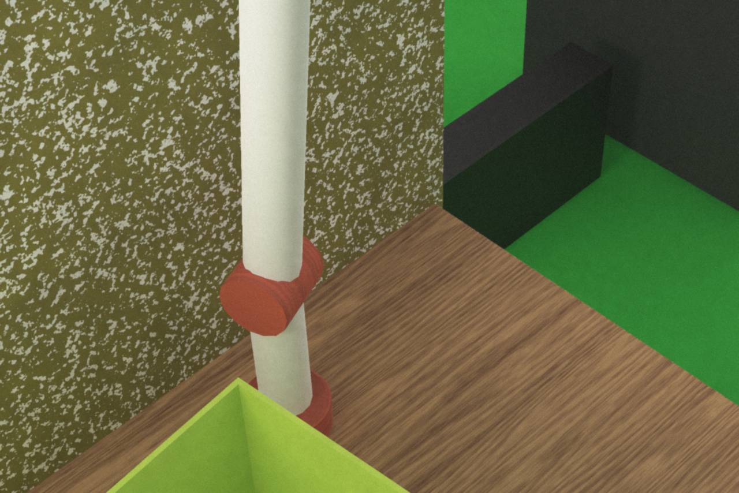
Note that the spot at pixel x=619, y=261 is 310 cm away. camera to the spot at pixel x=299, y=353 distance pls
144.1 cm
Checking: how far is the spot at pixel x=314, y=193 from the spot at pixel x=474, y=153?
129.7 cm
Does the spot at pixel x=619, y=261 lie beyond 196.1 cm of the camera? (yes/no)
yes
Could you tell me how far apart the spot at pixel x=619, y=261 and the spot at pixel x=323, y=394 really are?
169.4 cm
